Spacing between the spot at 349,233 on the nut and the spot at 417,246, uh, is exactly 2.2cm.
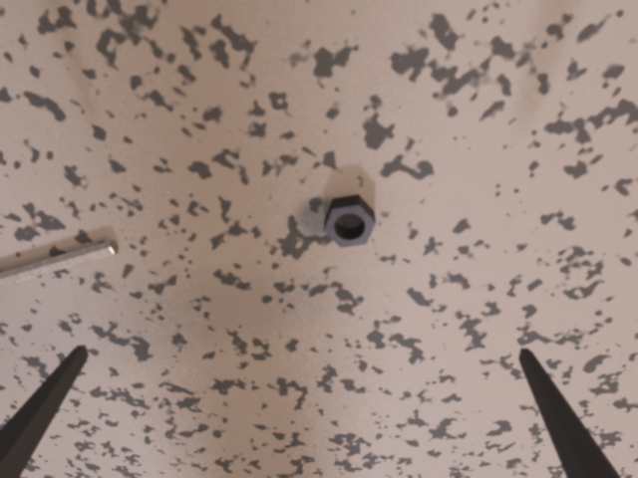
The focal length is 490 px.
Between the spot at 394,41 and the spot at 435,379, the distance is 12cm.
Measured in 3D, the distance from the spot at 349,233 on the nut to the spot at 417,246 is 2.2cm.
